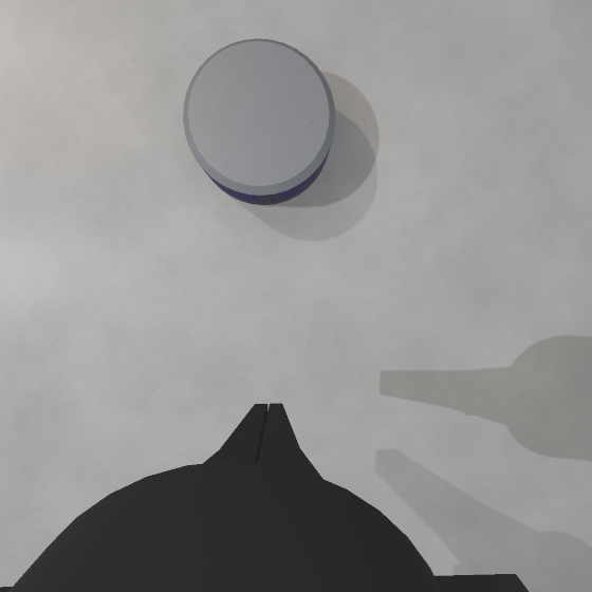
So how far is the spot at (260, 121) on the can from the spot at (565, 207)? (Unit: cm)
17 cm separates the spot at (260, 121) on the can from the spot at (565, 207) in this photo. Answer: 17
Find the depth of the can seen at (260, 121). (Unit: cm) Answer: 15.4
